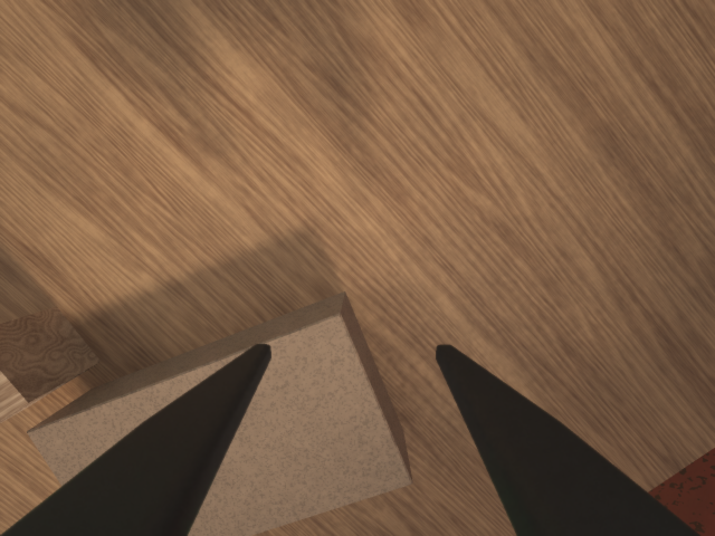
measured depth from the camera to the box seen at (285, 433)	15 cm
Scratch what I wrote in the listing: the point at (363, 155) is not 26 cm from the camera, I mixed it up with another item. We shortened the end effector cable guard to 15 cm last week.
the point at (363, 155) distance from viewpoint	16 cm
